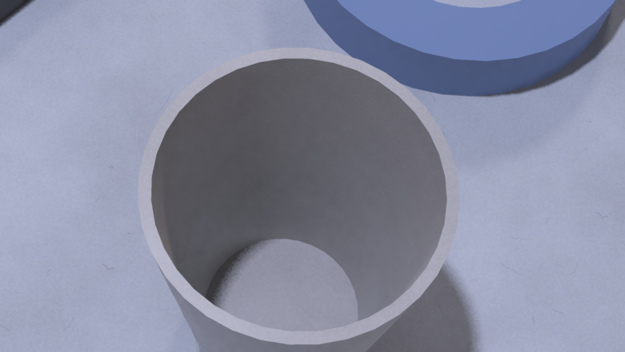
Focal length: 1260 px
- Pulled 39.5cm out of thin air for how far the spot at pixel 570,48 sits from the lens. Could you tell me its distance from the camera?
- 40.8cm.
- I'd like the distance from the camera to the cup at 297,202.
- 36.6cm.
